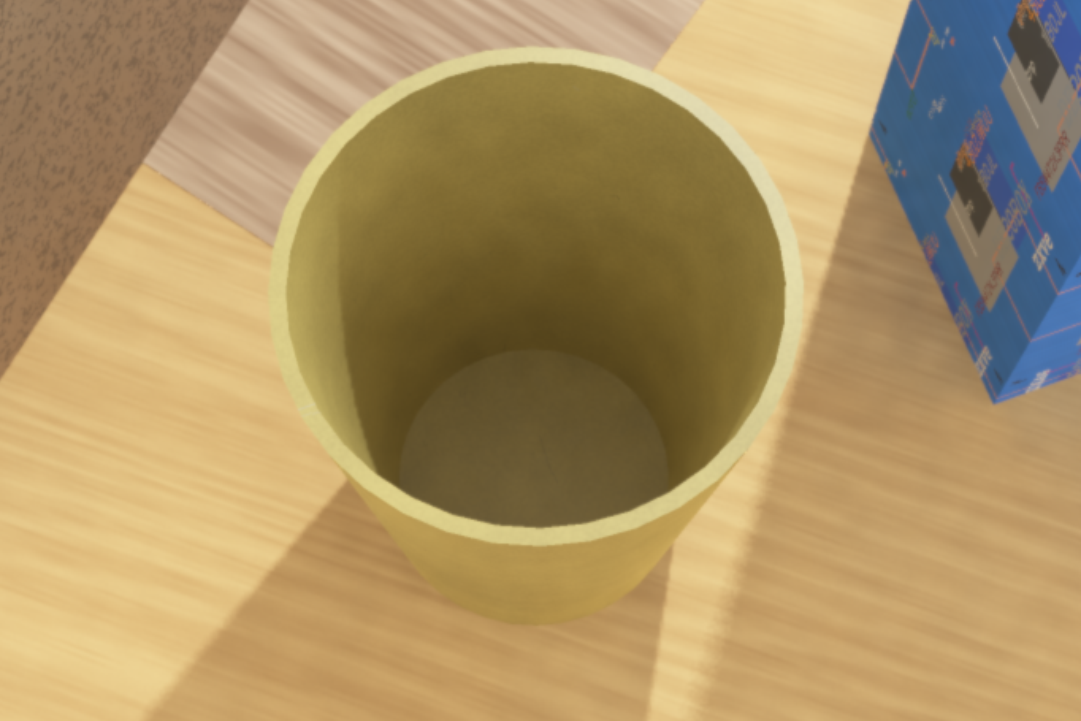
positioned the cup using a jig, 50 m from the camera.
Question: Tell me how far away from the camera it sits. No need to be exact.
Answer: I think there's been a mix-up: it looks like 50 centimeters, not 50 m.

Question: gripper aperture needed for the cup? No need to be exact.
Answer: 9 centimeters wide.

